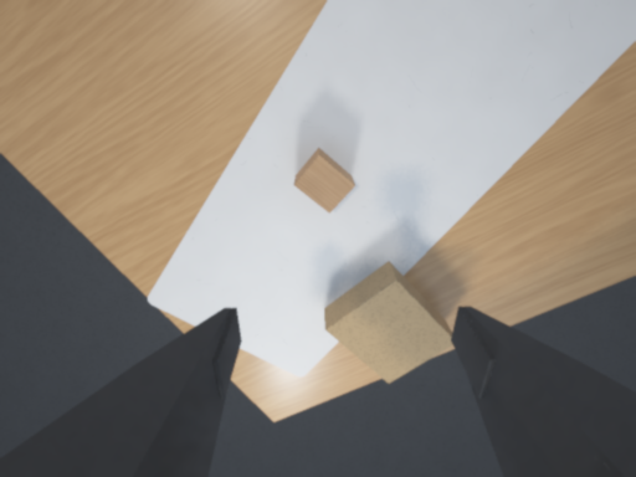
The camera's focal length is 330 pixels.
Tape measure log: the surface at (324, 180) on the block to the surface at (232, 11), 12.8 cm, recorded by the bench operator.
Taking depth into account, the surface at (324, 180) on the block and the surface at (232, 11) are 12.8 cm apart.
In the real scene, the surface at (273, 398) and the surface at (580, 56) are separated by 42.9 cm, point to point.
